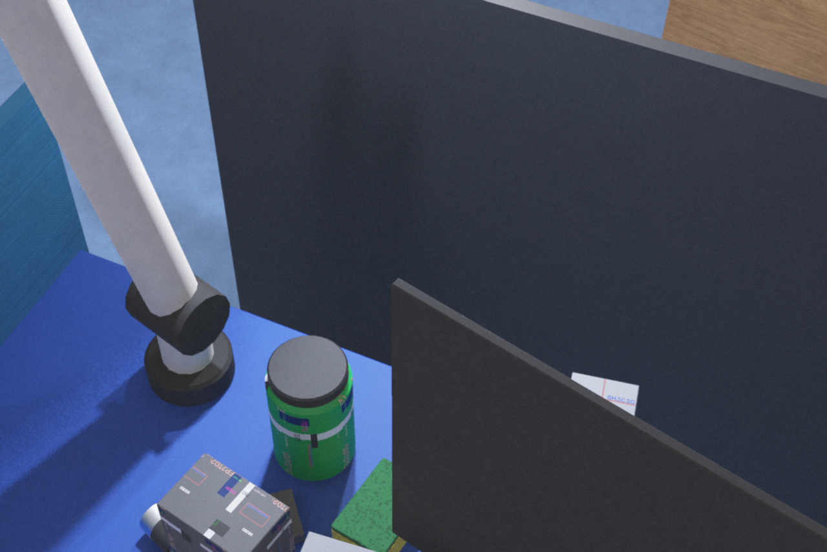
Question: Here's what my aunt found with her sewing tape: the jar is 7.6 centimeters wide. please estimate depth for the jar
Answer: 109.3 centimeters

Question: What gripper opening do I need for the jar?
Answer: 7.6 centimeters

